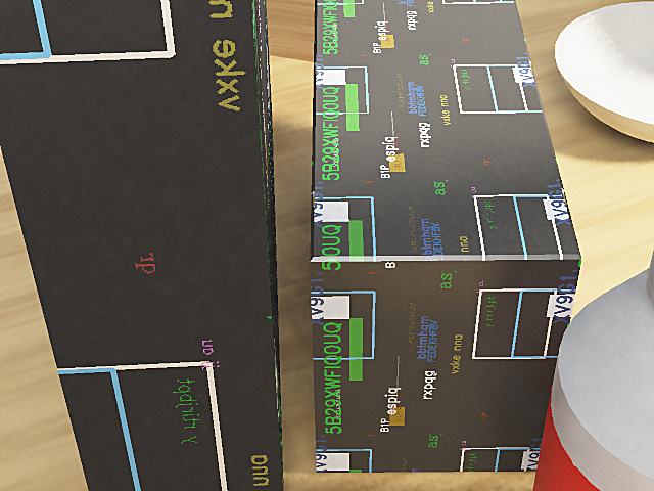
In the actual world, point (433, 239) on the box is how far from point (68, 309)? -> The 3D distance between point (433, 239) on the box and point (68, 309) comes to 8 cm.
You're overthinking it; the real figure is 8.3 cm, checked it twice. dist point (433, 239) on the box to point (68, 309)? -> Between point (433, 239) on the box and point (68, 309), the distance is 8.3 cm.
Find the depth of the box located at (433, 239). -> The z-distance from the camera to the box located at (433, 239) is 25.4 cm.
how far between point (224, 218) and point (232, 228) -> The 3D distance between point (224, 218) and point (232, 228) comes to 0.3 cm.
